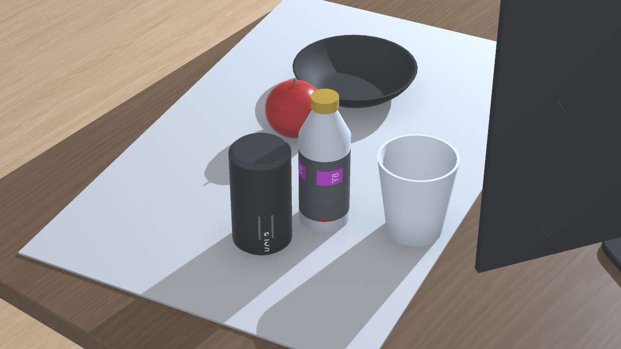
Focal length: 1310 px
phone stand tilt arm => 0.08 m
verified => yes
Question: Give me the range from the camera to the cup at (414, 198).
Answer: 1.38 m

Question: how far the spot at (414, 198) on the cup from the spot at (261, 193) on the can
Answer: 0.16 m

